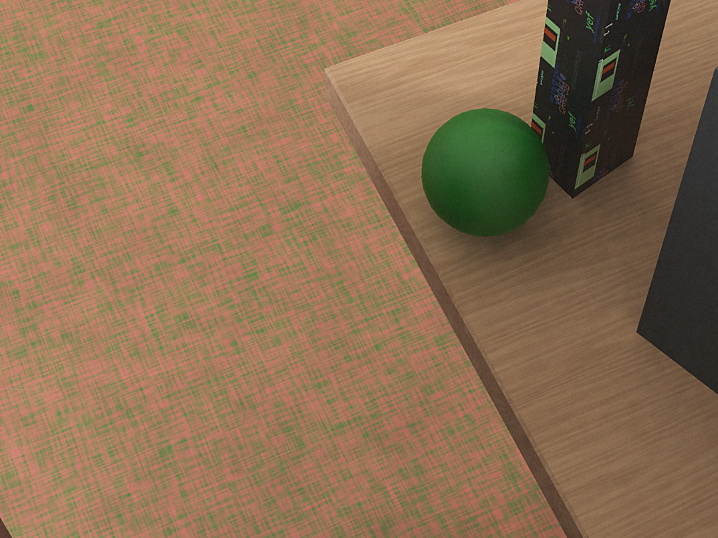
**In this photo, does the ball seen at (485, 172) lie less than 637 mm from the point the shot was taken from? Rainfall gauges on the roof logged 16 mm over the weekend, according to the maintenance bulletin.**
No

